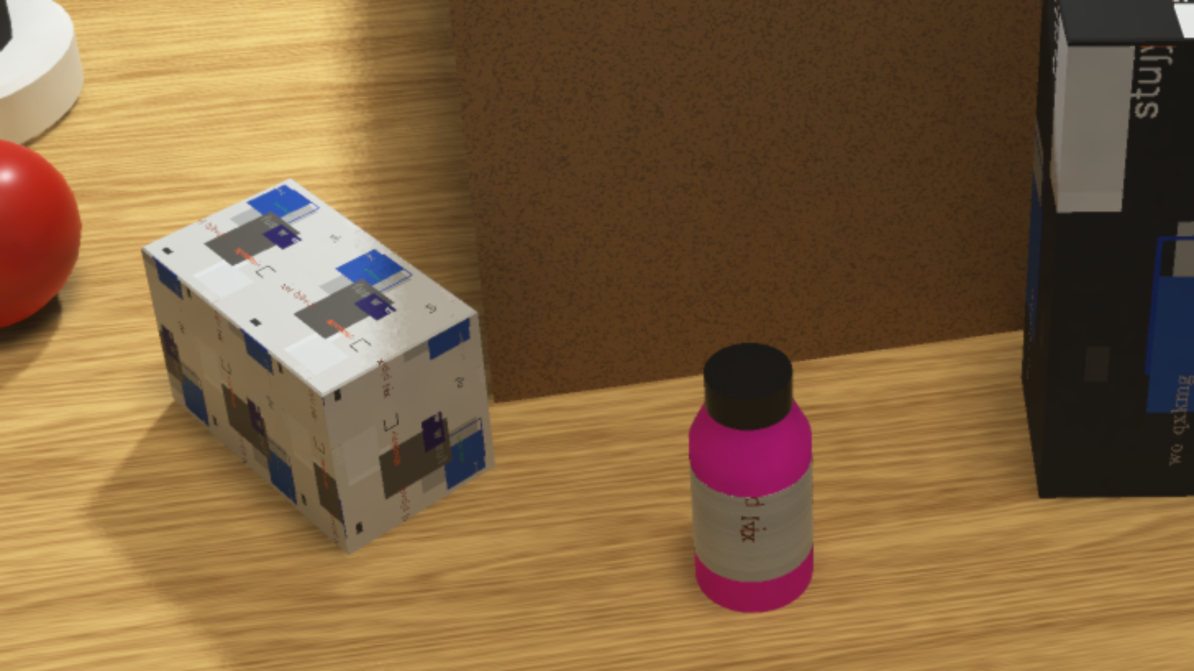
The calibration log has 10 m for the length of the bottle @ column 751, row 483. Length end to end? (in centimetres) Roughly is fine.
That 10 m doesn't fit this picture. I'd estimate 10 centimeters.
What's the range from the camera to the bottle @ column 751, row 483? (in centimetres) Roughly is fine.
about 68 centimeters
